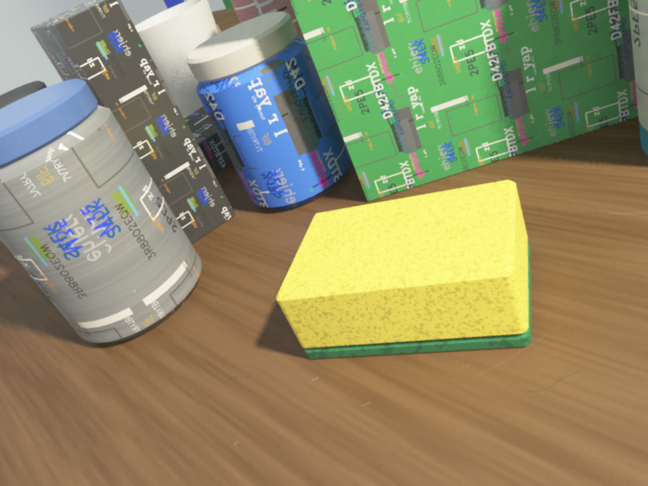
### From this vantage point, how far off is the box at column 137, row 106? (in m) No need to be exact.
0.35m

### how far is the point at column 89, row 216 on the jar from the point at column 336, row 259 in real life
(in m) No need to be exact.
0.13m

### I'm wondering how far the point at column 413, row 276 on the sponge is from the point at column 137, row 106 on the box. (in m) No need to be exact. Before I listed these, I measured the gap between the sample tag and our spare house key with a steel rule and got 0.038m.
0.22m

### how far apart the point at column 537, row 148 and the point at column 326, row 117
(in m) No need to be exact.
0.13m

